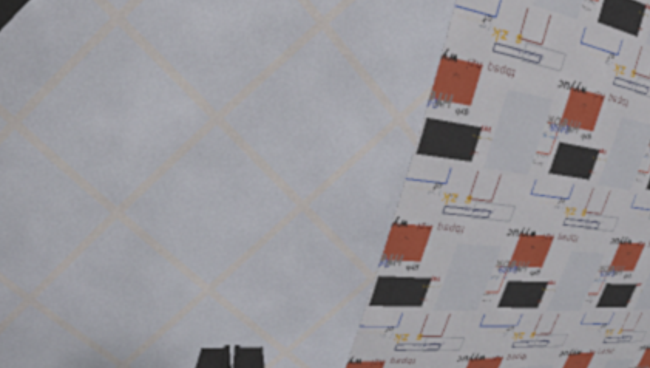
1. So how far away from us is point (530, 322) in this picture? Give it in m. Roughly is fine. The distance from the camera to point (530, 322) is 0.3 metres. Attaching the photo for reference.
0.3 metres
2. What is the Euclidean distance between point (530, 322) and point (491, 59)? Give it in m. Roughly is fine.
0.13 metres
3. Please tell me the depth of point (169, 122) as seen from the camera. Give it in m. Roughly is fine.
0.21 metres
